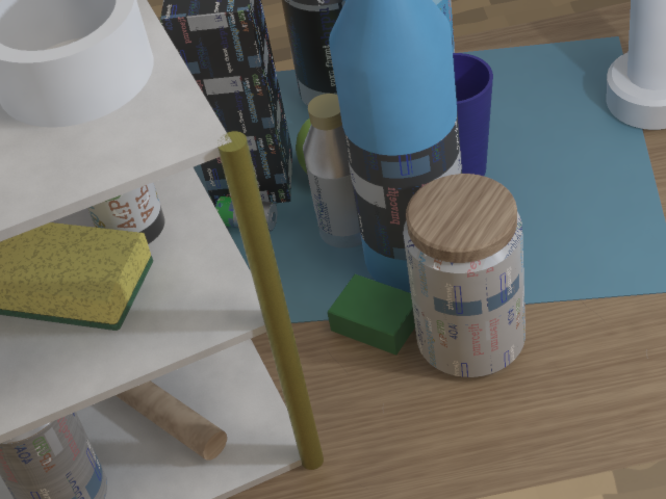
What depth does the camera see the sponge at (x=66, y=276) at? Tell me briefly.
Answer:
The depth of the sponge at (x=66, y=276) is 82.8 cm.
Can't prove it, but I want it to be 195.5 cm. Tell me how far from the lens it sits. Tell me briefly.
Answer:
Seen from the camera, the sponge at (x=66, y=276) lies at a depth of 82.8 cm.
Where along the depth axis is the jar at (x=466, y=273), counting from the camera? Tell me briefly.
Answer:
The range from the camera to the jar at (x=466, y=273) is 87.5 cm.
